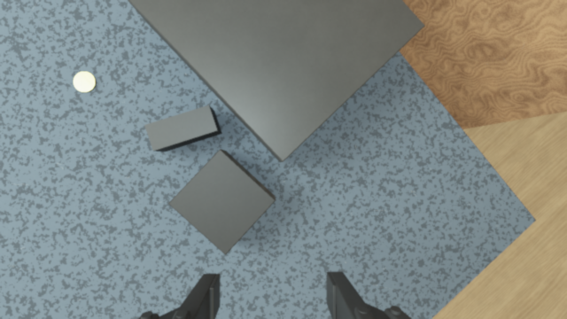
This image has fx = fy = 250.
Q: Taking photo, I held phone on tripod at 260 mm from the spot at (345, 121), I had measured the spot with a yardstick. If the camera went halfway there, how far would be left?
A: 130 mm.
